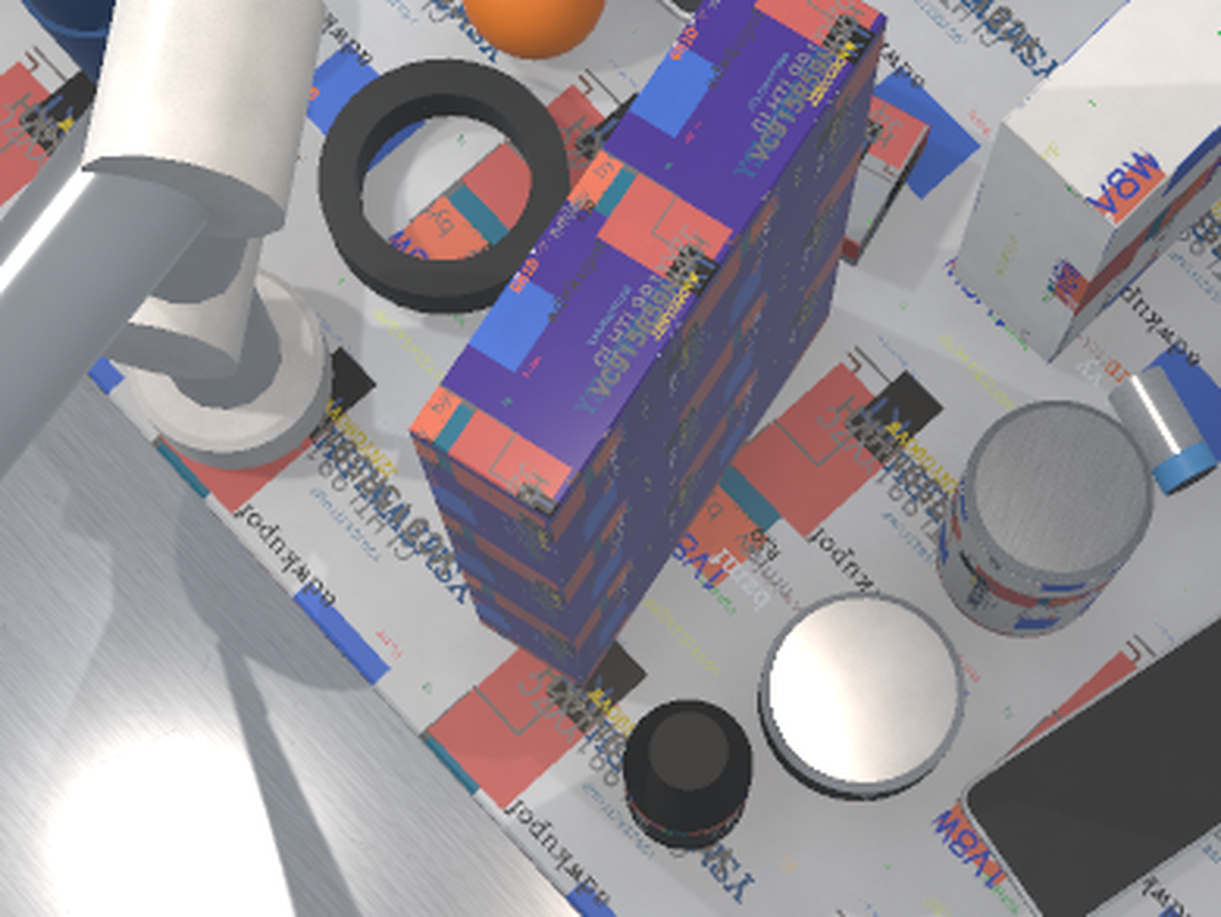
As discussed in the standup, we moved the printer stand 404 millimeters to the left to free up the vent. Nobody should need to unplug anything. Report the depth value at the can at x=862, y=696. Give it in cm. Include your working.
Actual size ≈ 8.4 cm
Edges: (759, 696), (962, 696)
Apparent size = 962 − 759 = 203 px
Focal length ≈ 2430 px
Distance = focal length × actual size ÷ apparent size = 2430 × 8.4 ÷ 203 = 100.6 cm
